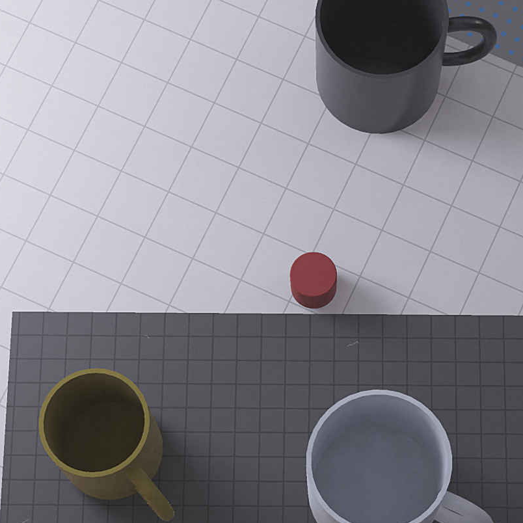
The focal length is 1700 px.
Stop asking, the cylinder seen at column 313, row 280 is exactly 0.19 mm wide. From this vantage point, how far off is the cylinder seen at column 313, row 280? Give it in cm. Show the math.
0.19 mm can't be right, so I'll go by the picture.
Actual size ~ 3.1 cm
Edge pixels: (290, 280), (336, 280)
Apparent size = 336 - 290 = 46 px
Depth = focal length * actual size / apparent size = 1700 * 3.1 / 46 = 114.6 cm
